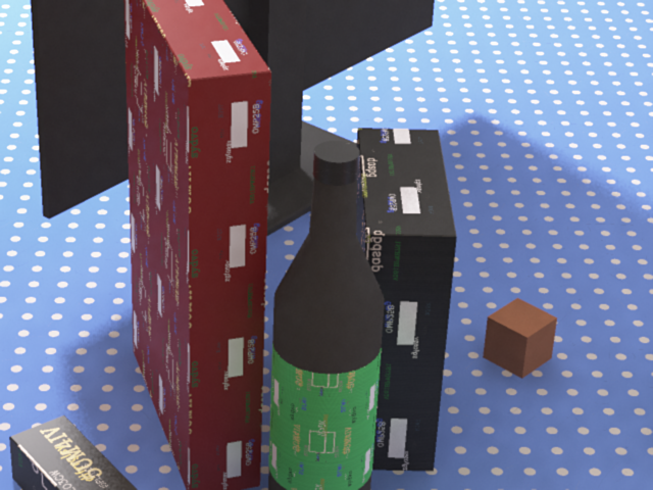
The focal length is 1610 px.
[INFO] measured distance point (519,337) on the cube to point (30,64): 0.751 m.
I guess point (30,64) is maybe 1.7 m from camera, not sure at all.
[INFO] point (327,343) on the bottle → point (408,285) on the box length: 0.1 m.
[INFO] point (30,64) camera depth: 1.823 m.
